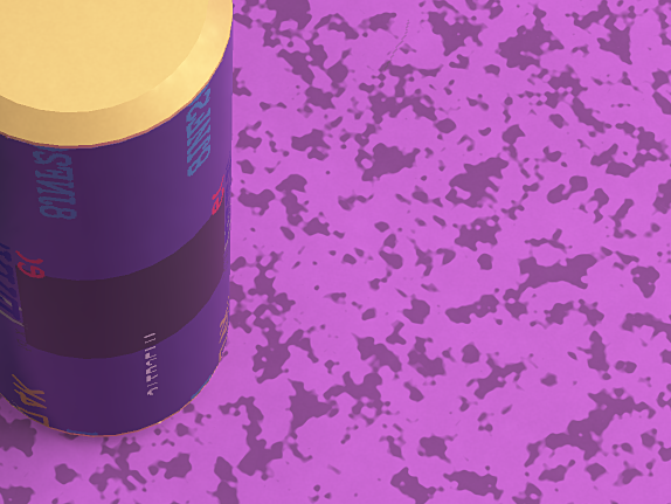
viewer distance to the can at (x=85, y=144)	18 in.
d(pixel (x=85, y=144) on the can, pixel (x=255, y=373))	5.3 in.
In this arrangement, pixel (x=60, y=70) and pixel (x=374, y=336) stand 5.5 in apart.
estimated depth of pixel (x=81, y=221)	18.1 in.
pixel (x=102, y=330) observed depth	19.6 in.
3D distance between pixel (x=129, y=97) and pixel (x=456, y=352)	5.6 in.
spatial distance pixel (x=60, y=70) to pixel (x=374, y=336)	5.5 in.
